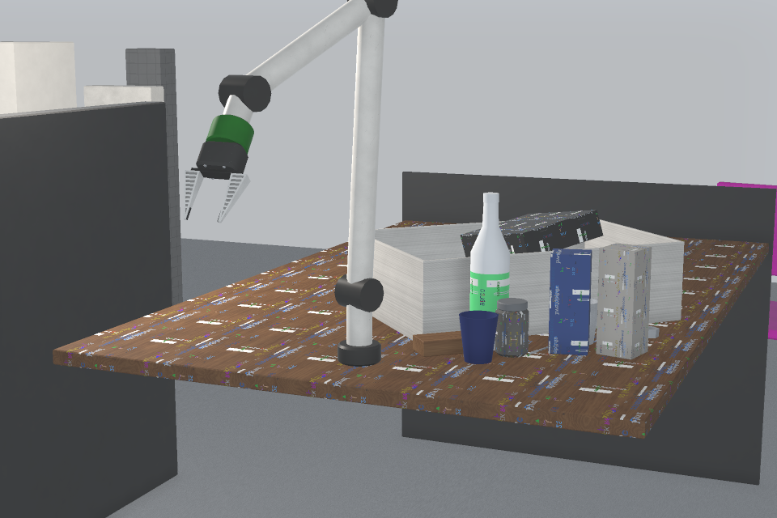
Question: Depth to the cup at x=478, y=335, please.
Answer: Approx. 2.25 metres

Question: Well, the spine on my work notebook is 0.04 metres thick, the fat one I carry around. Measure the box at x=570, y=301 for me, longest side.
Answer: Approx. 0.2 metres

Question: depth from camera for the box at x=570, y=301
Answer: Approx. 2.31 metres

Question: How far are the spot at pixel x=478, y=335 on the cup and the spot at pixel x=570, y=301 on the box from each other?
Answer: Approx. 0.2 metres

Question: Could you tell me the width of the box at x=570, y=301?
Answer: Approx. 0.08 metres

